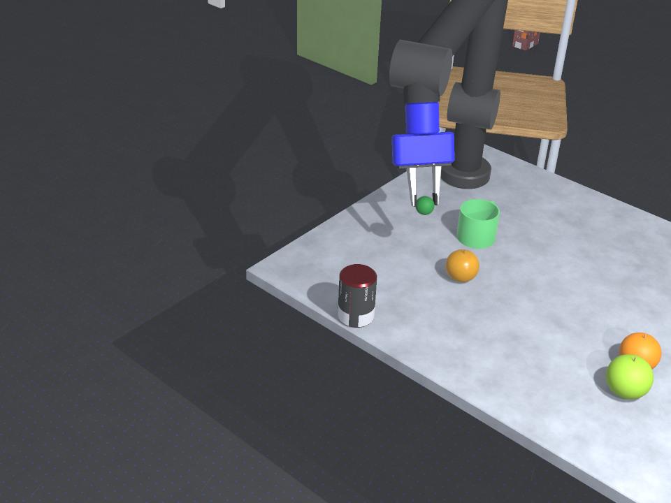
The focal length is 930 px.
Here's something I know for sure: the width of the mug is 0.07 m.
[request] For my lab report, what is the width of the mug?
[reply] 0.07 m
